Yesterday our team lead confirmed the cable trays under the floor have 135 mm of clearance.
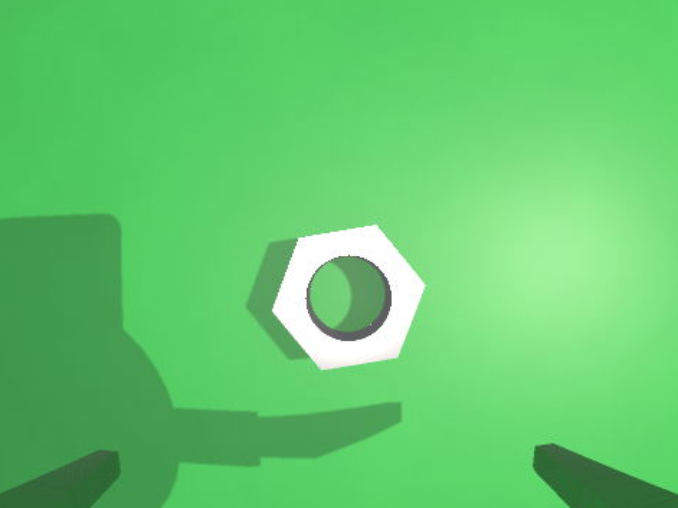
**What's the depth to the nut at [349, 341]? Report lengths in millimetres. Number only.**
134

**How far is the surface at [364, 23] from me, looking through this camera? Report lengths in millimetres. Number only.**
158

